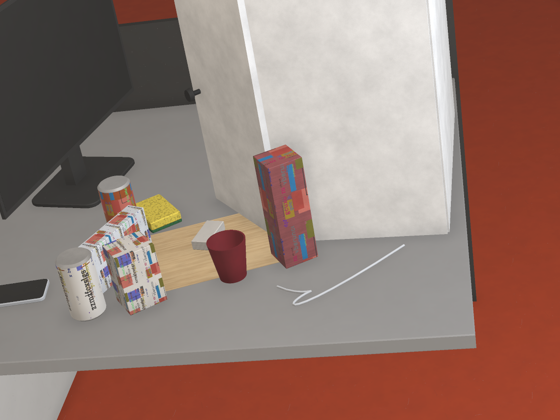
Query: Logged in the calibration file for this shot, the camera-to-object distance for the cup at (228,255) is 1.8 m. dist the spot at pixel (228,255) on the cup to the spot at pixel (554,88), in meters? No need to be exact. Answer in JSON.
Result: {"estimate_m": 2.3}
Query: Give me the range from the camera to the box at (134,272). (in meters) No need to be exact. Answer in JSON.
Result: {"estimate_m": 1.8}
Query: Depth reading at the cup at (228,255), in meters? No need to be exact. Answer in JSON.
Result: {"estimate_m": 1.8}
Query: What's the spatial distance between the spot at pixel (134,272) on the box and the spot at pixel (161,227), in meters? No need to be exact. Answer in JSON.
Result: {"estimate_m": 0.3}
